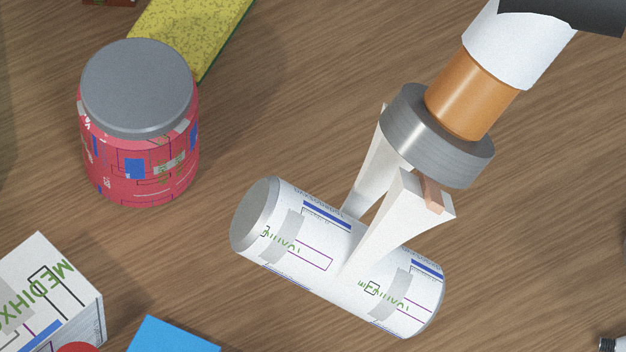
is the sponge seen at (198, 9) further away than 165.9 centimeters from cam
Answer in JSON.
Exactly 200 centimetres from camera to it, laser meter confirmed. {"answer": true}
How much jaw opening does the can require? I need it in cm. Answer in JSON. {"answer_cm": 7}
